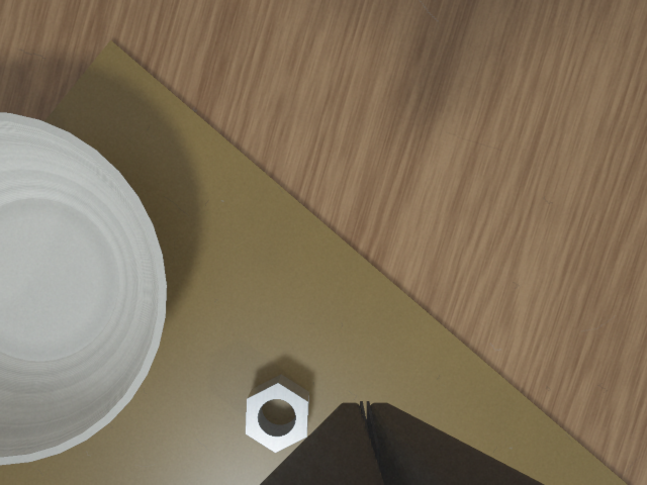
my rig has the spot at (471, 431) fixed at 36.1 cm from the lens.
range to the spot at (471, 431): 36.1 cm.
